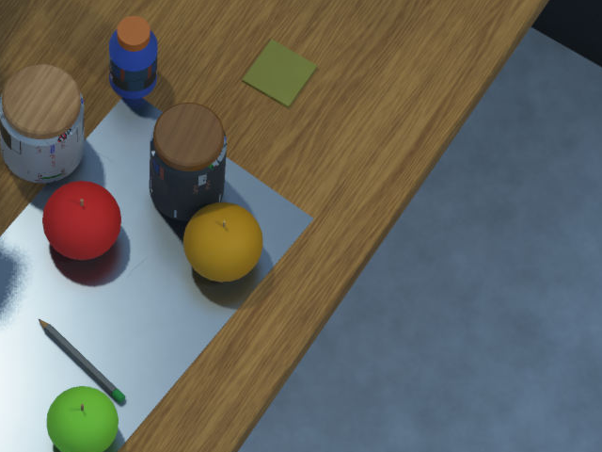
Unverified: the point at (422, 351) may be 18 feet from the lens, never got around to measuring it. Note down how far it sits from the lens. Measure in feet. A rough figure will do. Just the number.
16
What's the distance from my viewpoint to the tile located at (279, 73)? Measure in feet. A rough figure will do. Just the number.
13
